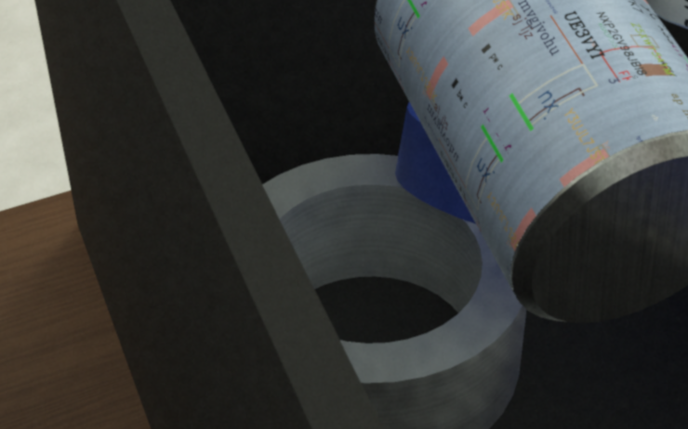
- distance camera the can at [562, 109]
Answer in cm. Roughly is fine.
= 37
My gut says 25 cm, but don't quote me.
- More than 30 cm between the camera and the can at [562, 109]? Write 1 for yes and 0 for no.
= 1
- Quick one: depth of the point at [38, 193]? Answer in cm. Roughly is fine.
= 189
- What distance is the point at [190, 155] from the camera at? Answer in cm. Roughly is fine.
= 29
